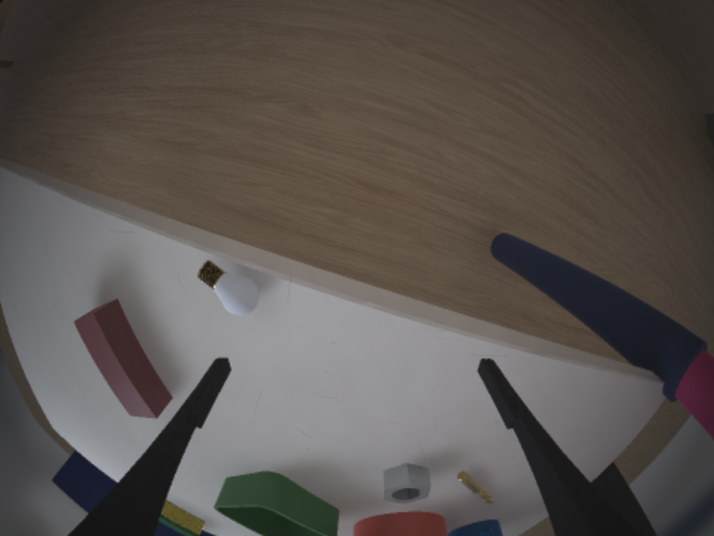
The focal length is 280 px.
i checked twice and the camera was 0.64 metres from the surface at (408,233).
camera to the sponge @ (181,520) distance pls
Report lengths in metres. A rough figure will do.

0.22 metres

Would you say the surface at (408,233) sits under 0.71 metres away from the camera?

yep

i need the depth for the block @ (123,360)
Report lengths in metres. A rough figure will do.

0.12 metres

